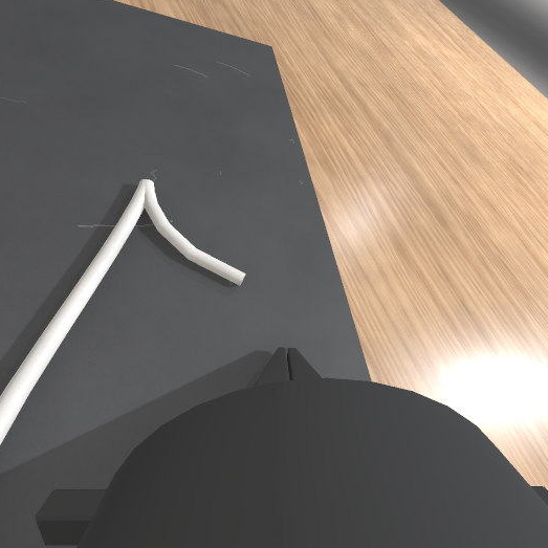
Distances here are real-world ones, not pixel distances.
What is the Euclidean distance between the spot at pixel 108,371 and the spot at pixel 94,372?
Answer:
0.004 meters
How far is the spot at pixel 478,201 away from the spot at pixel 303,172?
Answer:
0.168 meters
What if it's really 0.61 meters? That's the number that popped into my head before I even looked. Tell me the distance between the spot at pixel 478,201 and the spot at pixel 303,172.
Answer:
0.168 meters
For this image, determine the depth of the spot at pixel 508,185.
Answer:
0.272 meters
